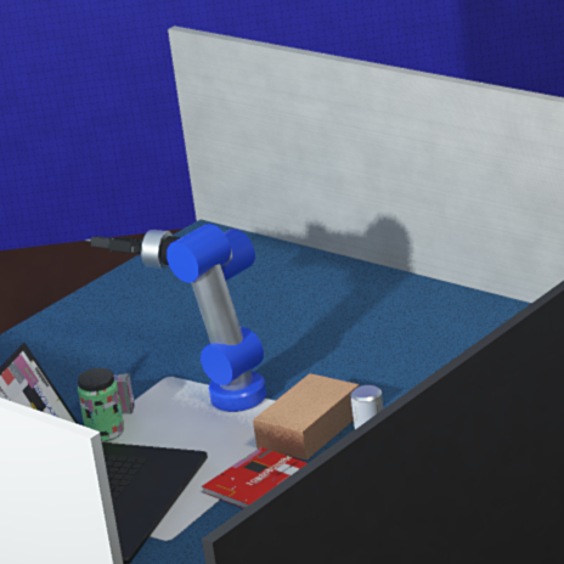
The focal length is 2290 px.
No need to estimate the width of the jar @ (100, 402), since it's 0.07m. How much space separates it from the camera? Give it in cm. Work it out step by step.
True span ≈ 7.0 cm (from the question)
Opposite edges: (82, 408), (119, 401)
Span in pixels = sqrt((119 - 82)^2 + (408 - 401)^2) = 38 px
Depth = focal length * true span / span in pixels = 2290 * 7.0 / 38 = 421.8 cm
